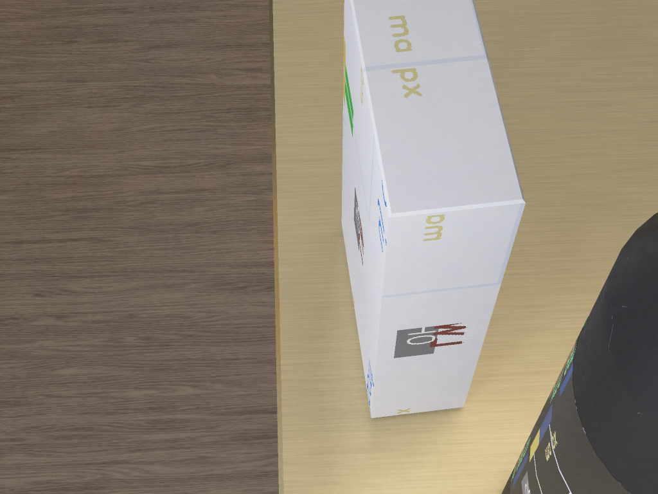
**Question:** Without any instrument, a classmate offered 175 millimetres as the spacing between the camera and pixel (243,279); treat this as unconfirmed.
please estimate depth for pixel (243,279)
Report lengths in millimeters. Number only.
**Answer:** 1395

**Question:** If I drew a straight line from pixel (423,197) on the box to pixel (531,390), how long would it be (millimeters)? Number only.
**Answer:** 168

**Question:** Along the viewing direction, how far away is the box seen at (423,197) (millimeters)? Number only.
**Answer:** 285

